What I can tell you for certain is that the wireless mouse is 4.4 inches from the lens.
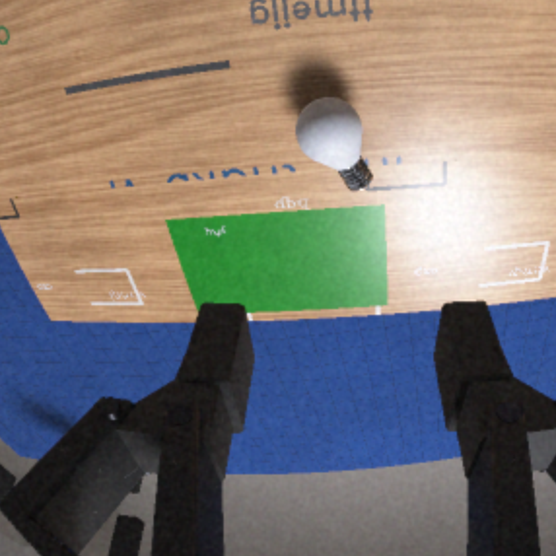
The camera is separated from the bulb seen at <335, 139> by 6.7 inches.
